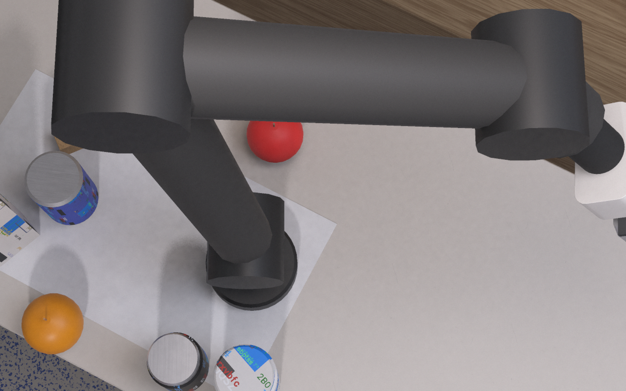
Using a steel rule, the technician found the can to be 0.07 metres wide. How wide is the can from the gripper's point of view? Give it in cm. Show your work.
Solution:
Real size ≈ 7.0 cm (your figure)
No estimate is needed, so the answer is 7.0 cm.
